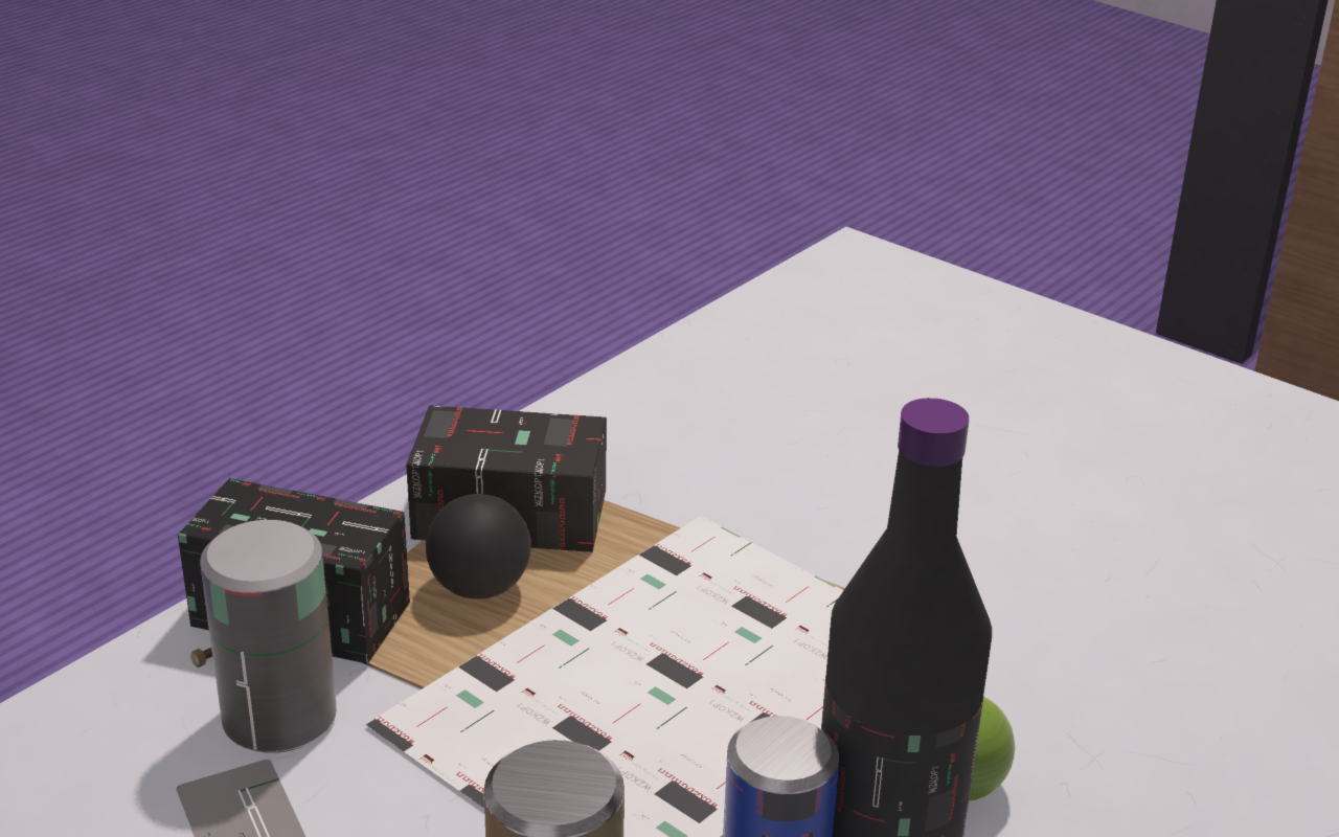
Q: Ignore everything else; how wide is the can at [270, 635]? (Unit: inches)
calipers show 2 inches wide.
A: 2
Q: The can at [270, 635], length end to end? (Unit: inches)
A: 4.2
